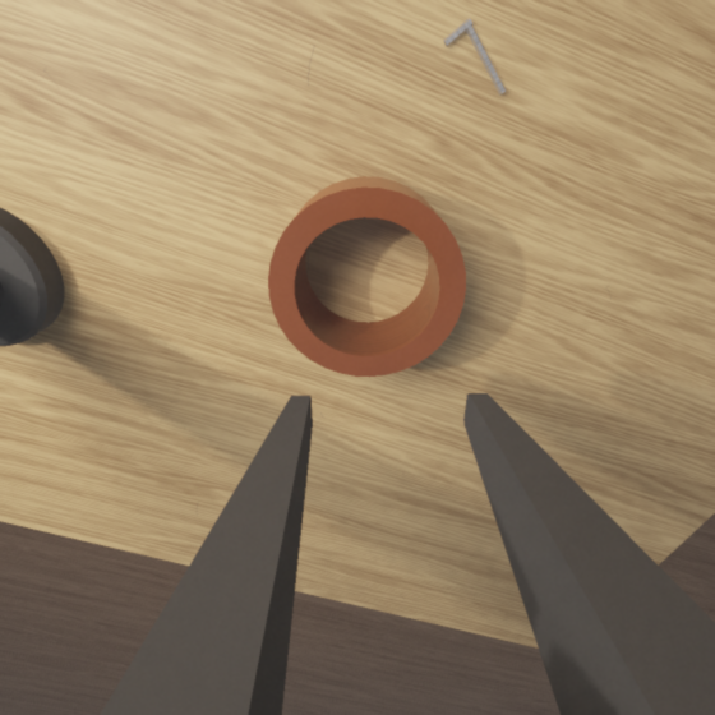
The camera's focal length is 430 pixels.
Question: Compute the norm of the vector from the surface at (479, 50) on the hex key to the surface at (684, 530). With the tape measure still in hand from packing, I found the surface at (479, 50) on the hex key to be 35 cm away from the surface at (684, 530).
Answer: 35 cm

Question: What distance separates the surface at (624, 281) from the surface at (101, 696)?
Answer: 206.9 cm

